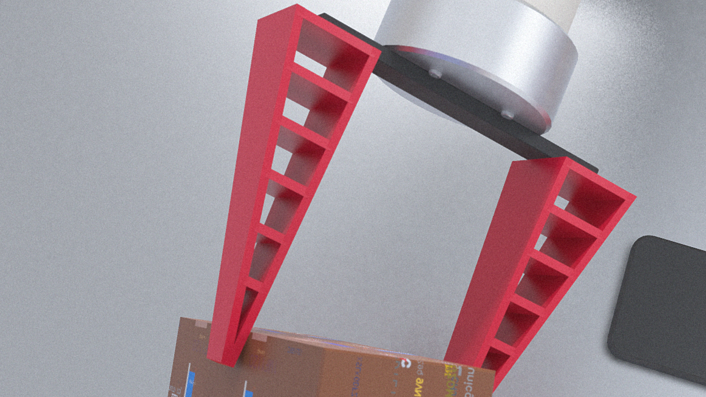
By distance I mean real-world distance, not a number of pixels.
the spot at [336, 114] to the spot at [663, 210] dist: 32 cm
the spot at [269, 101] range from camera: 47 cm
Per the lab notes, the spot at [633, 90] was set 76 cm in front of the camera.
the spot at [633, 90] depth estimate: 76 cm
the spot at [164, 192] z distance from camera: 74 cm
